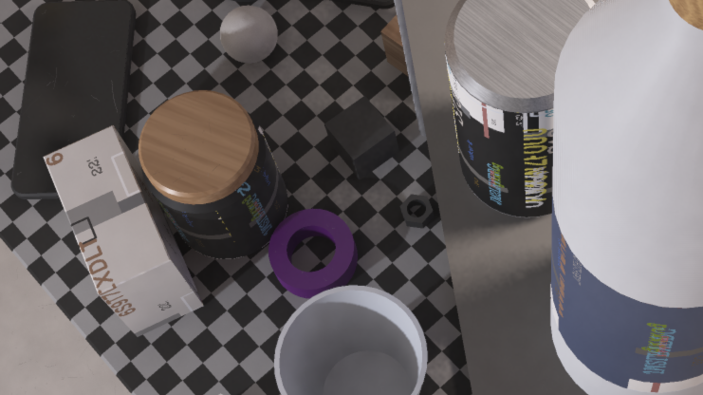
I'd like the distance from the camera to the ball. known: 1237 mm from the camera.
Based on your figure, 1237 mm.
